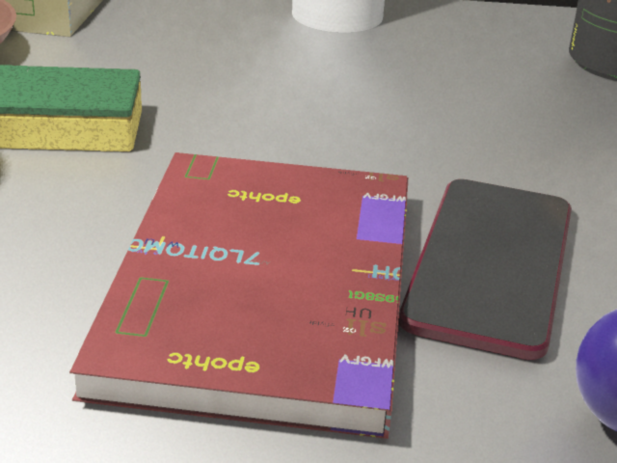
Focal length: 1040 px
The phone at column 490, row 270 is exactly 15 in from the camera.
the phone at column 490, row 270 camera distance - 15 in
